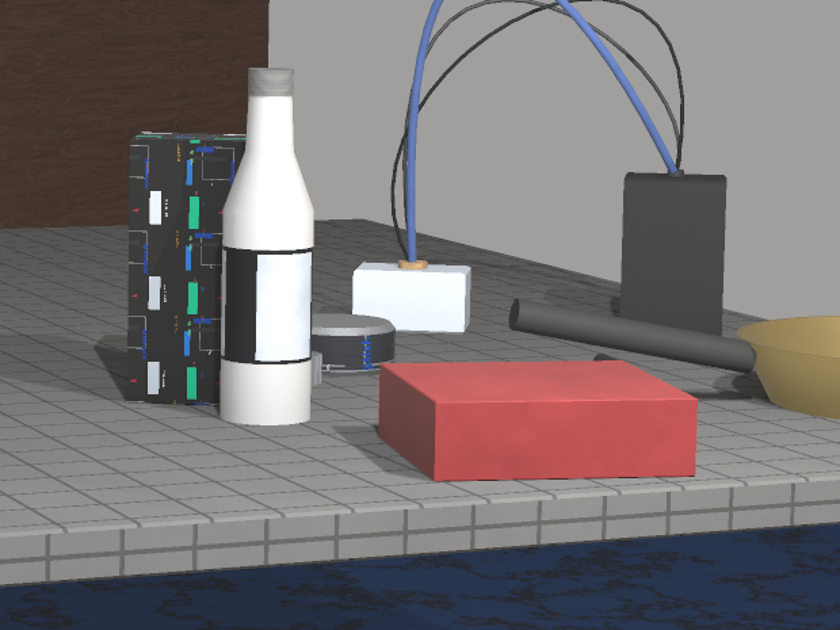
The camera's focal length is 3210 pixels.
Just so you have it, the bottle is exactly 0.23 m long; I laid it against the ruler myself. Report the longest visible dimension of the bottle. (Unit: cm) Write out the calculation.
Physical size = 23.0 cm (as stated)
So the length is 23.0 cm.
